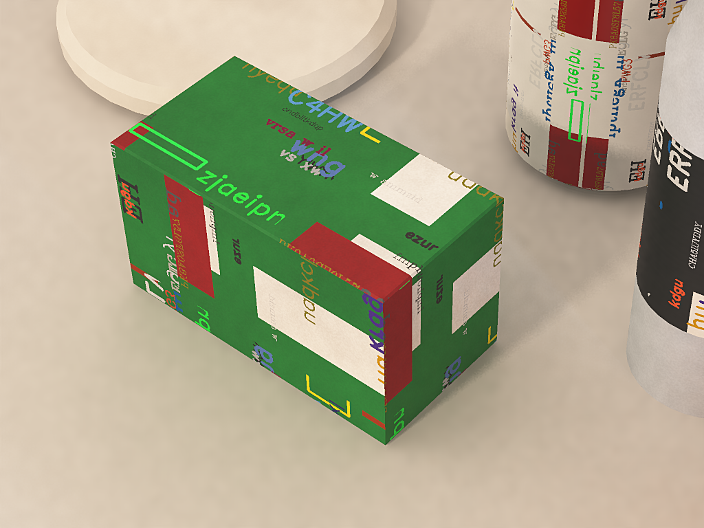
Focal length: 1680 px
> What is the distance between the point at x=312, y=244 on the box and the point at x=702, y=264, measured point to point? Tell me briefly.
About 12.7 cm apart.
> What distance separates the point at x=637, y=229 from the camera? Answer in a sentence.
The depth is 66.1 cm.
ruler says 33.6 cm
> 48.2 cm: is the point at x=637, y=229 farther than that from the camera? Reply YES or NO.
NO
